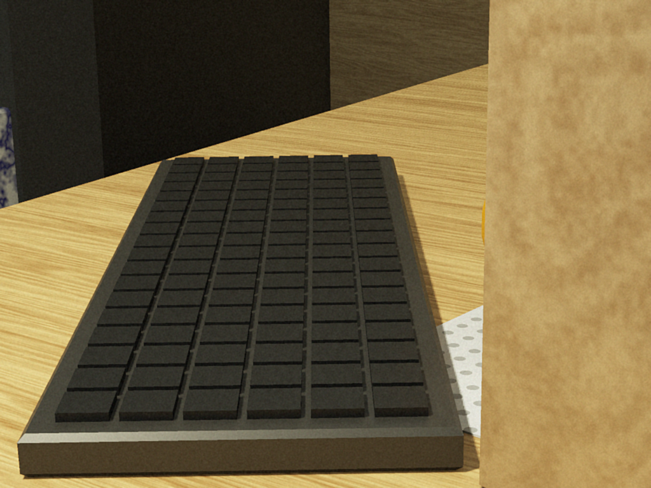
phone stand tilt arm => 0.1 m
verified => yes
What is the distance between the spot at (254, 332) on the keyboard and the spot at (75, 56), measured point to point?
Roughly 1.19 m
